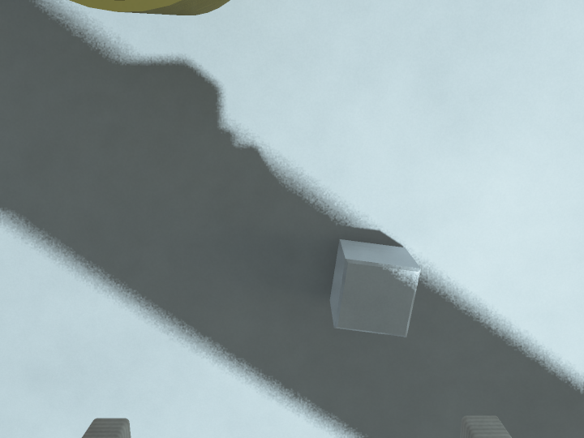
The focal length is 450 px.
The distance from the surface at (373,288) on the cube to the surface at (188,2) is 13 centimeters.
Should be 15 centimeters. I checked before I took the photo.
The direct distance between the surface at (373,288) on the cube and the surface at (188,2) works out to 15 centimeters.
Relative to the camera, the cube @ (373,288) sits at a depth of 23 centimeters.
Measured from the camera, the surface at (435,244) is 26 centimeters away.
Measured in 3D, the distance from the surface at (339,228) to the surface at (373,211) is 2 centimeters.
